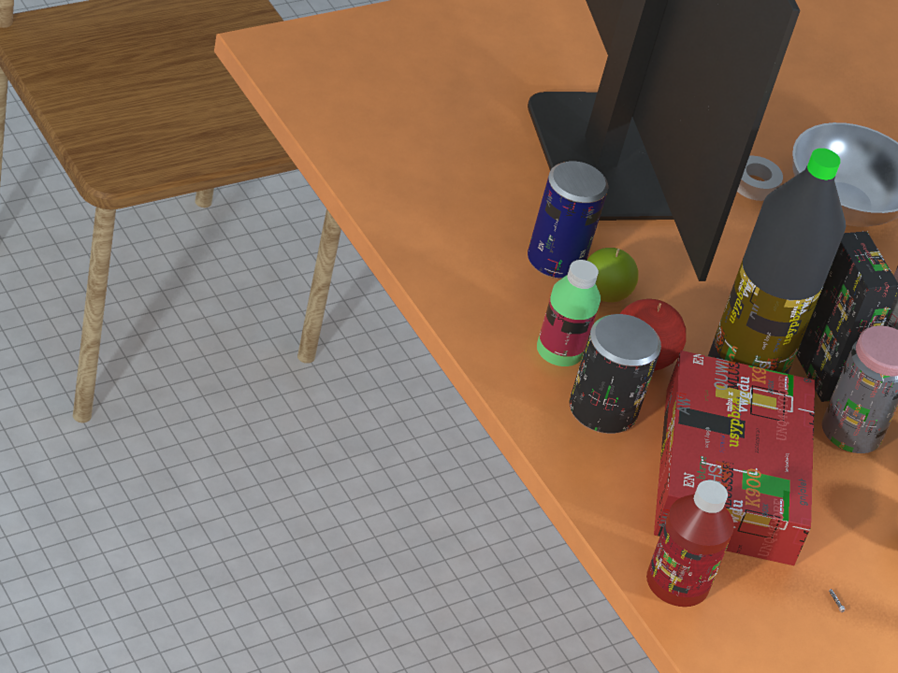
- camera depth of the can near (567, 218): 8.7 feet
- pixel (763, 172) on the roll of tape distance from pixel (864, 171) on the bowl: 0.4 feet
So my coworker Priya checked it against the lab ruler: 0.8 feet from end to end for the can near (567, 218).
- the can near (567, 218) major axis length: 0.8 feet
